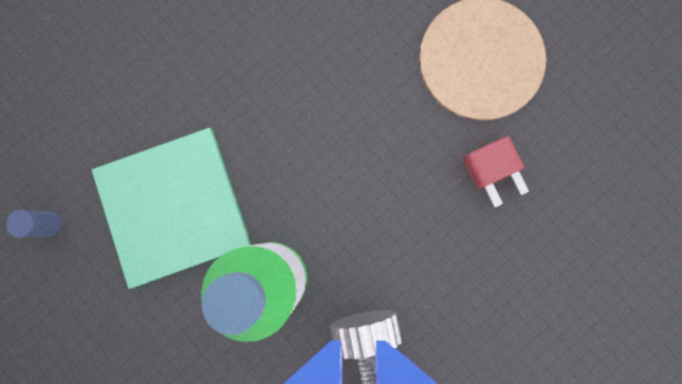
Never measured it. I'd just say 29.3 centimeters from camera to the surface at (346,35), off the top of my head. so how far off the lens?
Approximately 35.1 centimeters.
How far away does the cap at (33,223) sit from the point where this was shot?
I'd say 31 centimeters.
